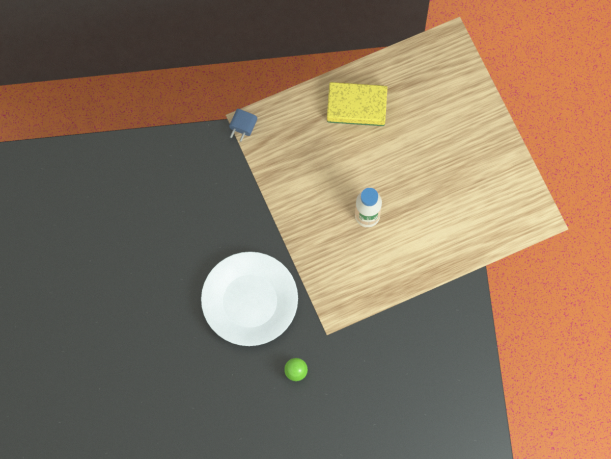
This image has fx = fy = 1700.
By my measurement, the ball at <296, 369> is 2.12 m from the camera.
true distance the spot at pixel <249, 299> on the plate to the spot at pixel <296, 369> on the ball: 0.12 m
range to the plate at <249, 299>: 2.17 m
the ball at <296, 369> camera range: 2.12 m
